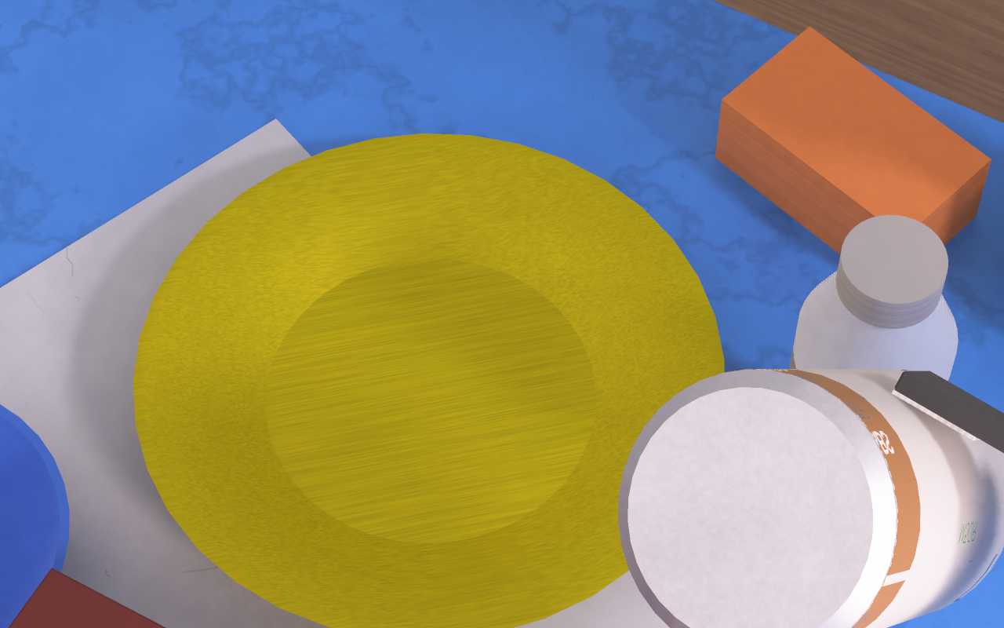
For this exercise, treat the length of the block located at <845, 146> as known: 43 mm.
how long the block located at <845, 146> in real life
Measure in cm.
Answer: 4.3 cm
